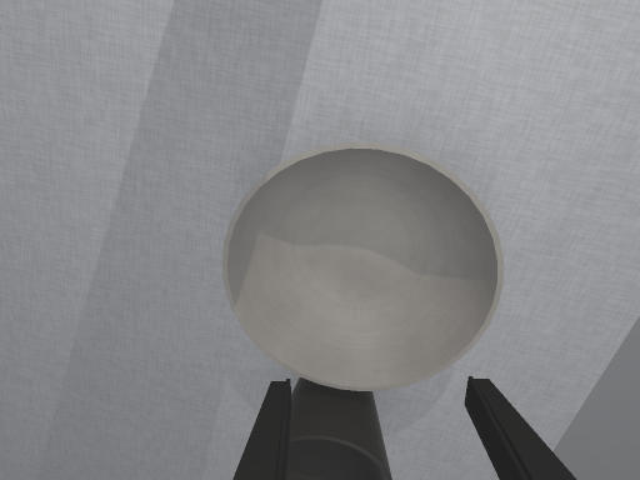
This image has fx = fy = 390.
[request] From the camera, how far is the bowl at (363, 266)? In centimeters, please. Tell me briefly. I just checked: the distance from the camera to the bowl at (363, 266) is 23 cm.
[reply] The camera is separated from the bowl at (363, 266) by 23 cm.
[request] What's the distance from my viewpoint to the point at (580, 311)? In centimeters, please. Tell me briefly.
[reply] The range from the camera to the point at (580, 311) is 23 cm.
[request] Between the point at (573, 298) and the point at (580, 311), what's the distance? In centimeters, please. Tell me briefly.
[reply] Measured point to point, the point at (573, 298) and the point at (580, 311) are 1 cm apart.
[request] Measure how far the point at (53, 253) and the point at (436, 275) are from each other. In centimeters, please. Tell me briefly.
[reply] The 3D distance between the point at (53, 253) and the point at (436, 275) comes to 24 cm.
